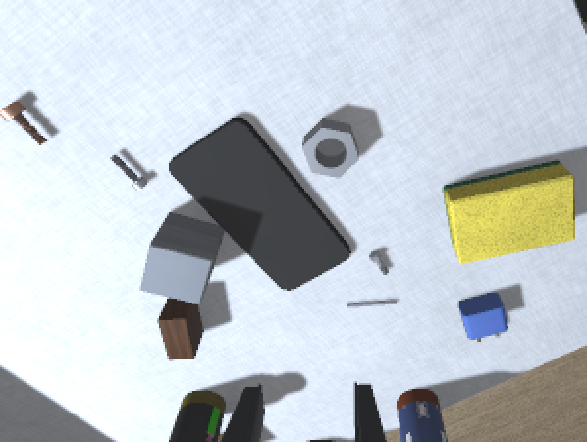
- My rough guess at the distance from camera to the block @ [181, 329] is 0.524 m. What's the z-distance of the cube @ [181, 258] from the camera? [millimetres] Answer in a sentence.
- The cube @ [181, 258] has a depth from the camera of 375 mm.
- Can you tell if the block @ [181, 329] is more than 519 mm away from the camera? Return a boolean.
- false
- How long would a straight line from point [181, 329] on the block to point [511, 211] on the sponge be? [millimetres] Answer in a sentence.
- The segment joining point [181, 329] on the block and point [511, 211] on the sponge has a length of 300 mm.
